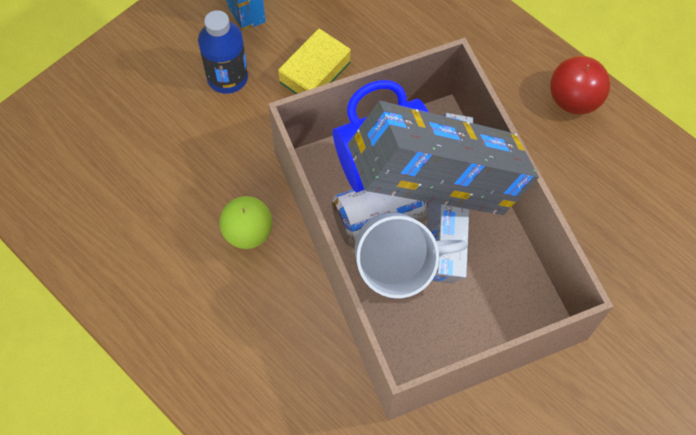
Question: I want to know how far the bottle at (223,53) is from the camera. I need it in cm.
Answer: 119.5 centimeters

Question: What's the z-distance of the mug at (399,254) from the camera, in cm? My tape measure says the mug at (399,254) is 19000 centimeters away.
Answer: It looks closer to 109.7 centimeters, so I'd double-check that 19000 centimeters.

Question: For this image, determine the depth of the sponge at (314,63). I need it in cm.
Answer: 125.7 centimeters

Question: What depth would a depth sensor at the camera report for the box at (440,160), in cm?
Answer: 98.6 centimeters

